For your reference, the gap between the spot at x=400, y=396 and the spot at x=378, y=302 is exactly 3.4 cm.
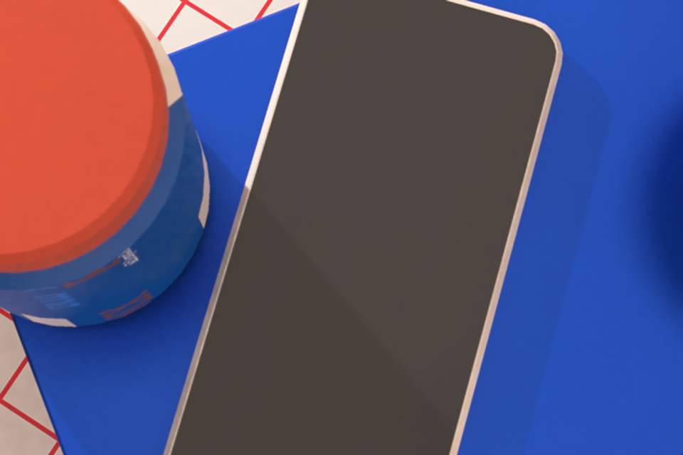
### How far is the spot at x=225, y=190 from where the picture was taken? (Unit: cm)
54.7

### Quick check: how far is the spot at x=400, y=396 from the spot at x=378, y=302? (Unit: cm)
3.4

